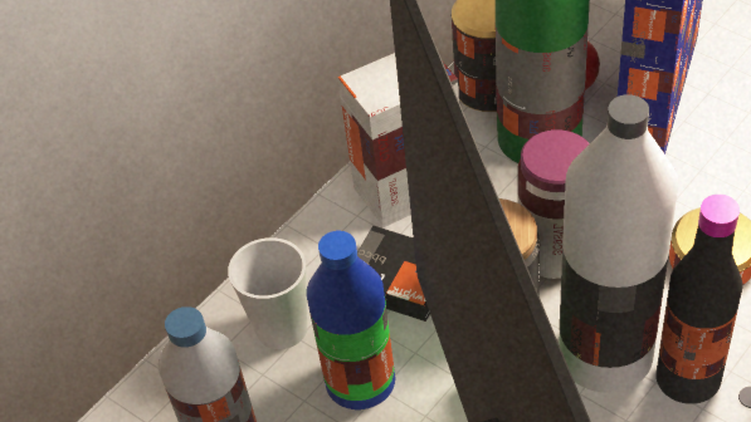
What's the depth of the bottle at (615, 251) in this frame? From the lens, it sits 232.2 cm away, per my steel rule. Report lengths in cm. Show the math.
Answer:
Distance = 232.2 cm (from the question)
No estimate is needed, so the answer is 232.2 cm.
